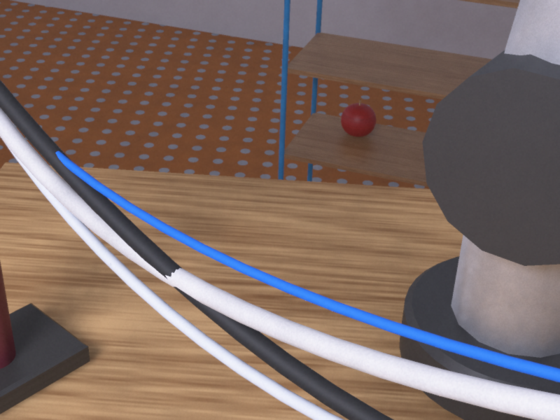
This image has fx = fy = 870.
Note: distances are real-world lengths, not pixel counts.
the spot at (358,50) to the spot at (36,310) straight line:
101.3cm
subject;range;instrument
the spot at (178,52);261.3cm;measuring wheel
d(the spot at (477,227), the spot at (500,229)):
1.2cm
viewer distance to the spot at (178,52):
261.3cm
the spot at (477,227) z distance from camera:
42.1cm
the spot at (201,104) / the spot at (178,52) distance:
36.8cm
